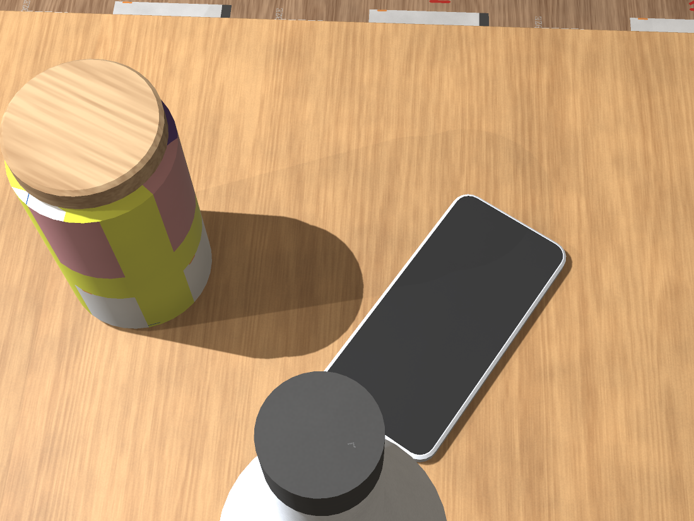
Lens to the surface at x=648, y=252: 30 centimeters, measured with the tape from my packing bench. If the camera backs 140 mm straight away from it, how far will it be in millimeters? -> That comes to 440 mm.
